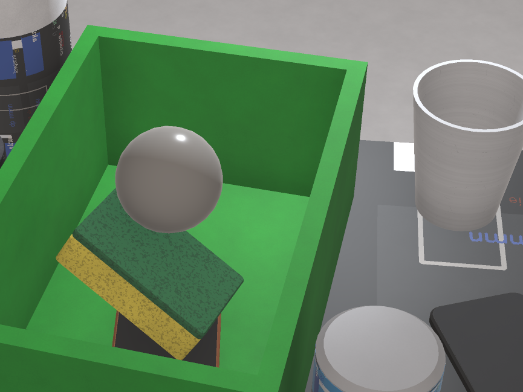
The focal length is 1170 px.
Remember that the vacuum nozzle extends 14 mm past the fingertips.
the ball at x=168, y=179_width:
65 mm.
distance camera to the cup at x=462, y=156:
785 mm.
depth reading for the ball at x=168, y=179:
697 mm.
